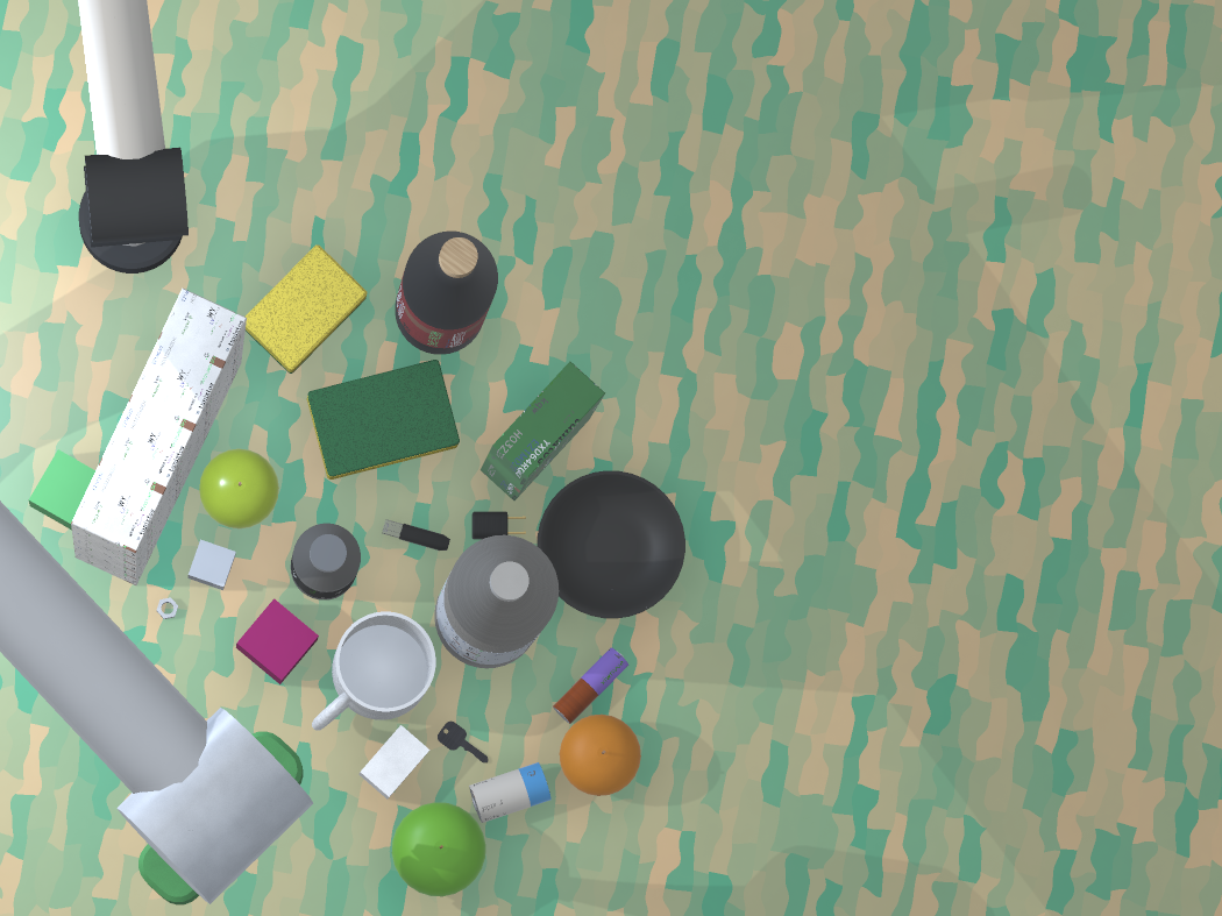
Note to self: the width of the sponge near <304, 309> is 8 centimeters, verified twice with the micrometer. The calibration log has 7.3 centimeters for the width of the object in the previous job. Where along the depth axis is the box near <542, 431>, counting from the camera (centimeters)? 628 centimeters from the camera.
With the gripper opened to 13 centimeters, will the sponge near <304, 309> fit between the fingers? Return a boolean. True
